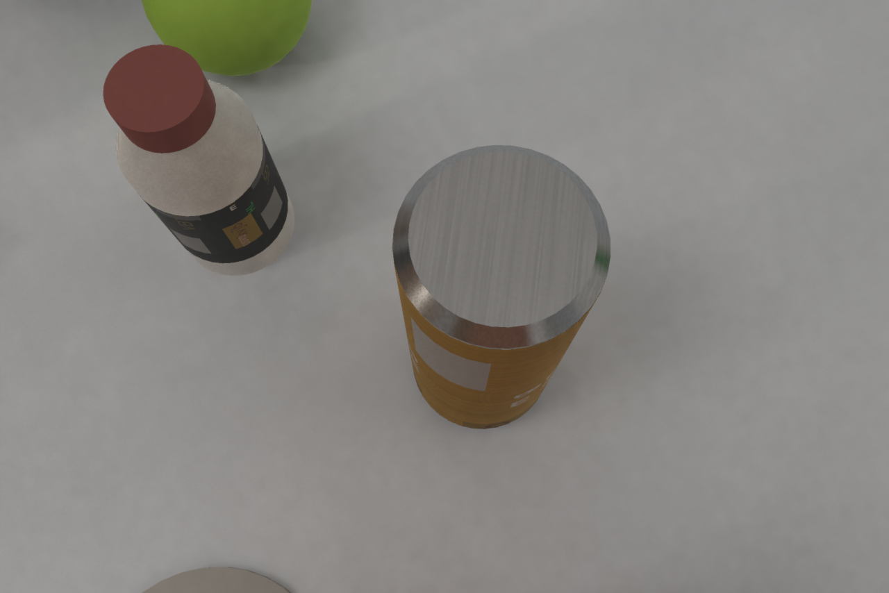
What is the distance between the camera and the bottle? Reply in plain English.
Roughly 25.4 centimetres.
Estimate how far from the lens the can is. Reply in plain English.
Maybe 18.9 centimetres.
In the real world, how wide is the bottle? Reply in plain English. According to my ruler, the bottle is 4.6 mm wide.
I think there's been a mix-up: it looks like 4.6 centimetres, not 4.6 mm.
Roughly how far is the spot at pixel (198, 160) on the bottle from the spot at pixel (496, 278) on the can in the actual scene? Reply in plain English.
Roughly 11.8 centimetres in a straight line.
